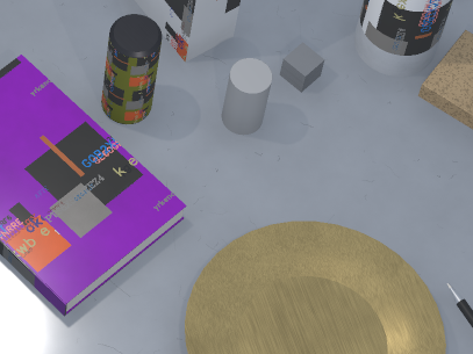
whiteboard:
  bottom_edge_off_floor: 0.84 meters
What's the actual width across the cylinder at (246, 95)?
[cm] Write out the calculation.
Depth ≈ 234.8 cm
Edge pixels: (226, 92), (267, 100)
Size in the image = √((267 − 226)² + (100 − 92)²) = 42 px
Focal length ≈ 2300 px
Real size = depth × size in the image / focal length = 234.8 × 42 / 2300 = 4.3 cm
